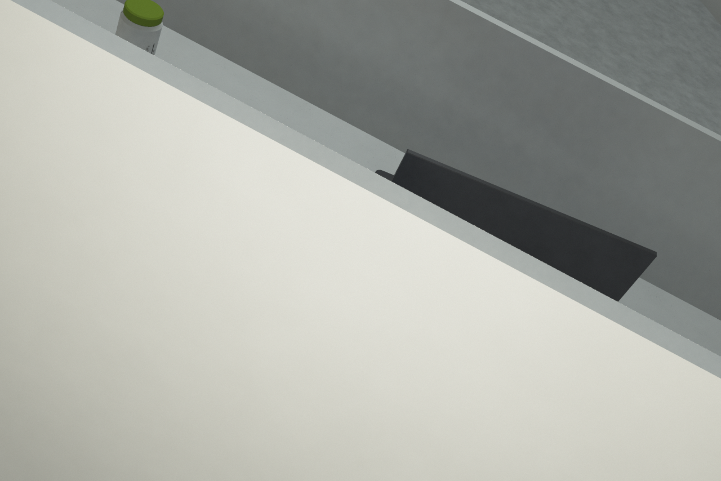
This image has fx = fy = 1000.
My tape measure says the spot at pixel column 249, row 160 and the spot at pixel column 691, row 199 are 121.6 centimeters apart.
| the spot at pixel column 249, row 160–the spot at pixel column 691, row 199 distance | 121.6 centimeters |
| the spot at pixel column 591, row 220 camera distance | 172.6 centimeters |
